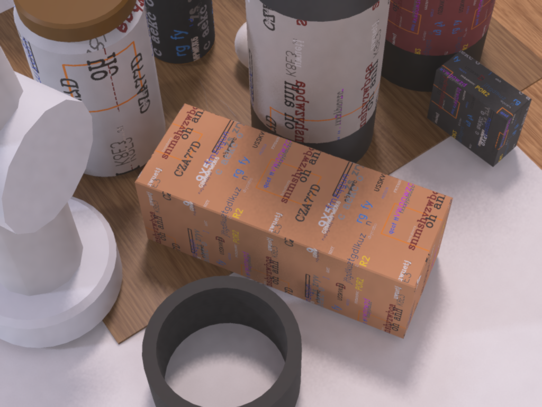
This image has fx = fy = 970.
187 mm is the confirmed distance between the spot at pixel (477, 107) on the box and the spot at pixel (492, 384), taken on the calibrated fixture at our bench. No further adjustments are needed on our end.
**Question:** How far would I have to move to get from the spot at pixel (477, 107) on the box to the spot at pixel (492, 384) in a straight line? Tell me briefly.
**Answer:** No need to estimate: it's 187 mm.

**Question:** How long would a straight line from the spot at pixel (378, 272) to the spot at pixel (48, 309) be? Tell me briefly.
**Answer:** I get 203 mm.

